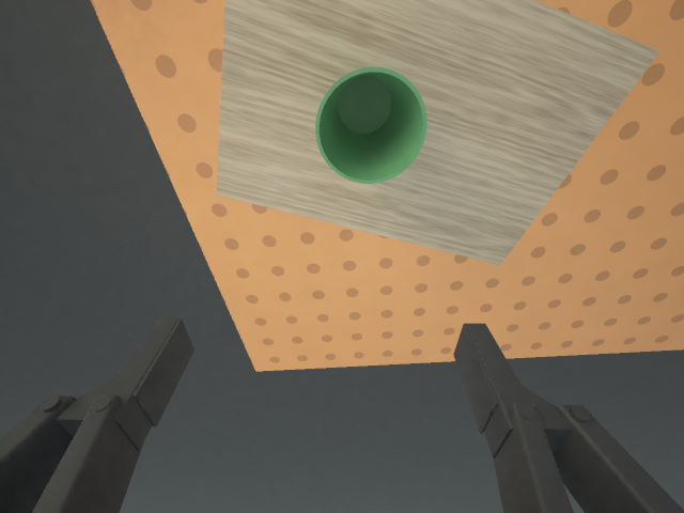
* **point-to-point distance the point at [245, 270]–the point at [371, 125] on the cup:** 27 cm
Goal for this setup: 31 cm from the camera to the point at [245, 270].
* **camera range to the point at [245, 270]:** 46 cm
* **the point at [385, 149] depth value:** 30 cm
